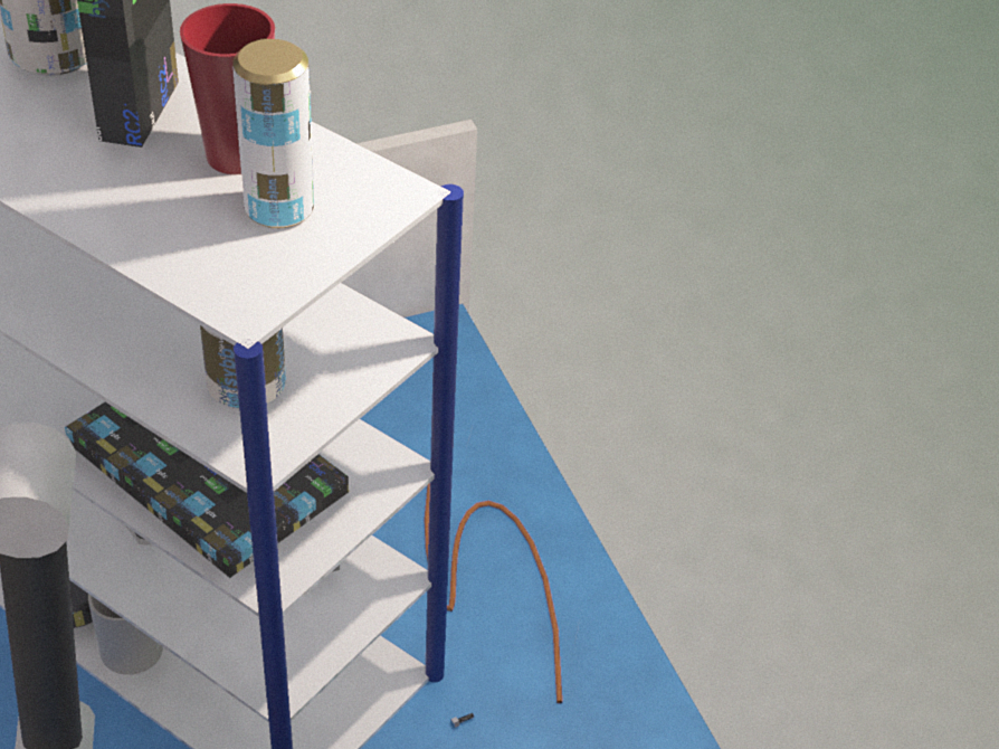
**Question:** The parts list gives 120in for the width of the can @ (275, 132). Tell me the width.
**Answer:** It looks closer to 2in, so I'd double-check that 120in.

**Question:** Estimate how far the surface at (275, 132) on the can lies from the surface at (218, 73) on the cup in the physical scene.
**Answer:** 3in

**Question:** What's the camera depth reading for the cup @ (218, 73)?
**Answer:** 48.5in

